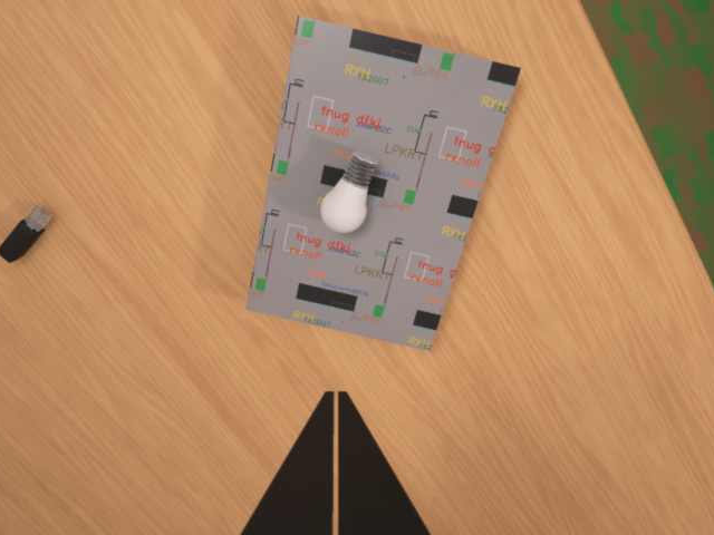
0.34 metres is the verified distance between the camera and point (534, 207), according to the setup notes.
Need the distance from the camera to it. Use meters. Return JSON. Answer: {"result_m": 0.34}
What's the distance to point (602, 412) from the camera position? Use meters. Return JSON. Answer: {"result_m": 0.39}
